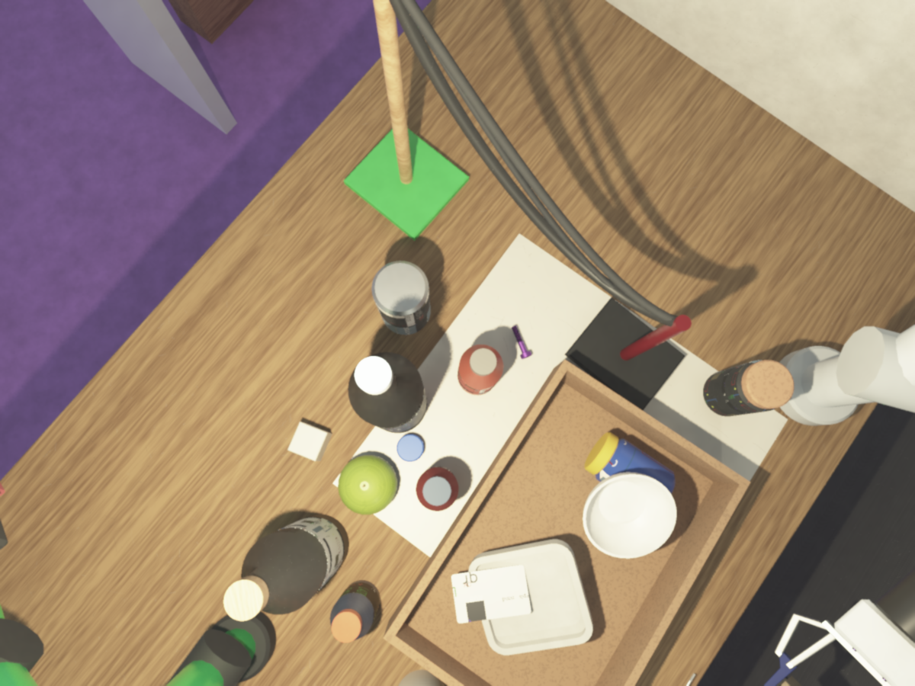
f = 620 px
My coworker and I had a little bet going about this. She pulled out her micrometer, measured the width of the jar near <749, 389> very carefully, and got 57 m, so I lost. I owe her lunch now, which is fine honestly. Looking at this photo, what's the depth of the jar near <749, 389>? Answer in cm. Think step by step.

57 m can't be right, so I'll go by the picture.
Actual size ≈ 5.7 cm
Endpoints: (744, 364), (752, 413)
Apparent size = √((752 − 744)² + (413 − 364)²) = 50 px
Distance = focal length × actual size ÷ apparent size = 620 × 5.7 ÷ 50 = 70.7 cm
